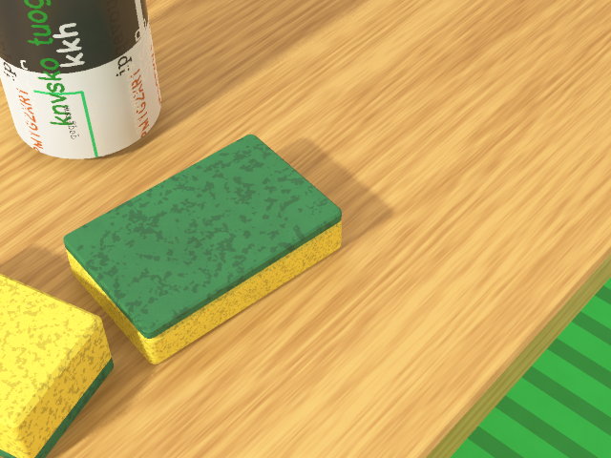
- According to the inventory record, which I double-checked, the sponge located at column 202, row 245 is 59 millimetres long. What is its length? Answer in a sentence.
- The longest visible dimension of the sponge located at column 202, row 245 is 59 millimetres.
